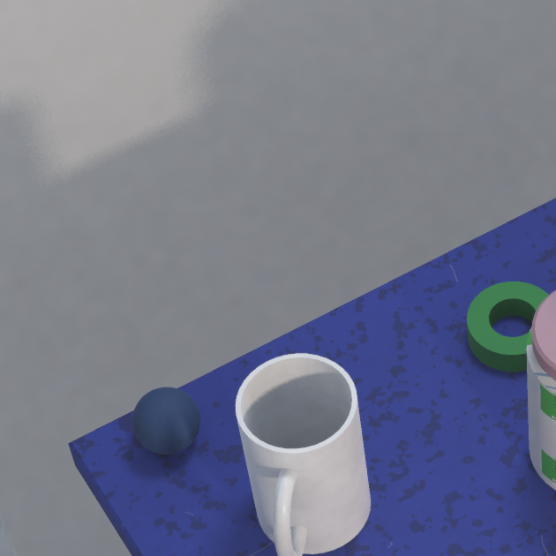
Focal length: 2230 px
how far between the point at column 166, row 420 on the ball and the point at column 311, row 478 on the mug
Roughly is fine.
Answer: About 13 centimeters.
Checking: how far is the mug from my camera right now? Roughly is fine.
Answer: It's about 132 centimeters away.
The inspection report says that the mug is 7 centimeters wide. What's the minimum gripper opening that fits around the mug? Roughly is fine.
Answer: 7 centimeters
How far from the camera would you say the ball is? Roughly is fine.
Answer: The camera is 141 centimeters from the ball.
